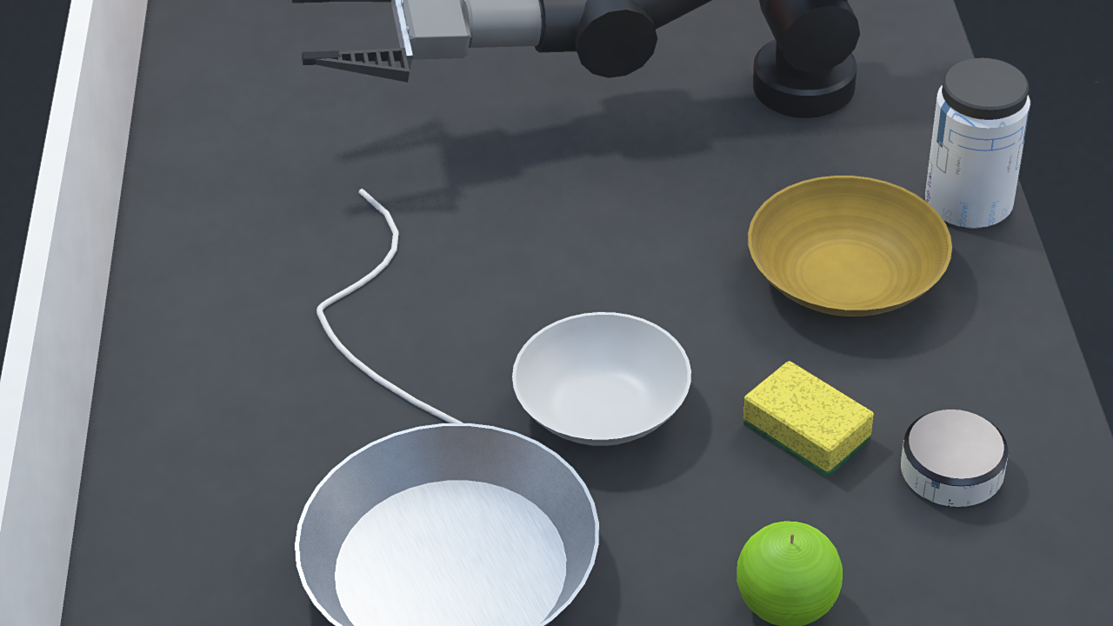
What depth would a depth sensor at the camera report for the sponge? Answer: Relative to the camera, the sponge sits at a depth of 5.5 ft.
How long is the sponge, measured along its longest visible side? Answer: Along its longest axis, the sponge measures 0.3 ft.
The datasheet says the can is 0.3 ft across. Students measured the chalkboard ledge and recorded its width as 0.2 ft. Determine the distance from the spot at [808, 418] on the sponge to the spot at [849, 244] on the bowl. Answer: Taking depth into account, the spot at [808, 418] on the sponge and the spot at [849, 244] on the bowl are 0.9 ft apart.
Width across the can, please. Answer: The can has a width of 0.3 ft.
